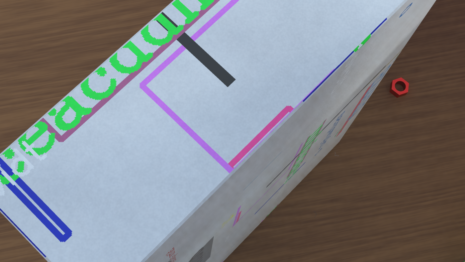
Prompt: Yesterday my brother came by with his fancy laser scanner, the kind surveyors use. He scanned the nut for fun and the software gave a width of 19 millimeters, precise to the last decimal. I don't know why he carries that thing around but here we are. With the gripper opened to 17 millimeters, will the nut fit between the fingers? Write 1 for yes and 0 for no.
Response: 0

